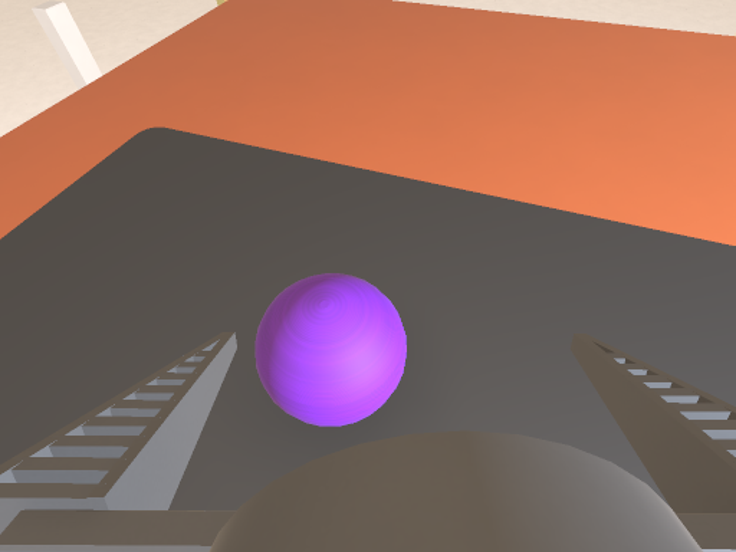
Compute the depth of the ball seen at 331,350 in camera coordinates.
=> The depth at the ball seen at 331,350 is 14.8 centimeters.
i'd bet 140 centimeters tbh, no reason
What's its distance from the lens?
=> The depth at the ball seen at 331,350 is 14.8 centimeters.
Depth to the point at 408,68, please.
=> The distance between the lens and the point at 408,68 is 42.9 centimeters.
